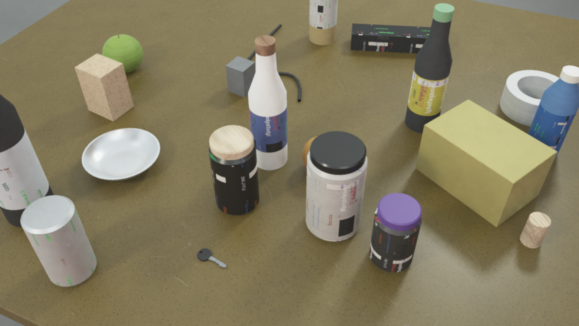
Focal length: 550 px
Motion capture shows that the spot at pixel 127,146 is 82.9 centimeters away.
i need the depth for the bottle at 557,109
That's 74.5 centimeters.
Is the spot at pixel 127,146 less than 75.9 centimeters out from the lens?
No.
